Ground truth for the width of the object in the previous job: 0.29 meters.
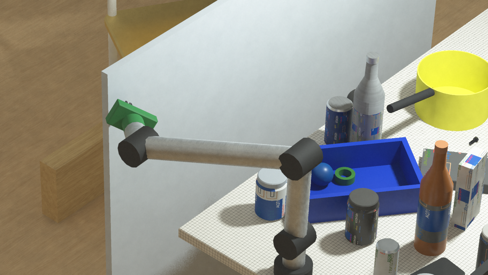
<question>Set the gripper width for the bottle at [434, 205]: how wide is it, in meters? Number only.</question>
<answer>0.07</answer>
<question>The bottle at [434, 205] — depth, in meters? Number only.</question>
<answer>4.21</answer>
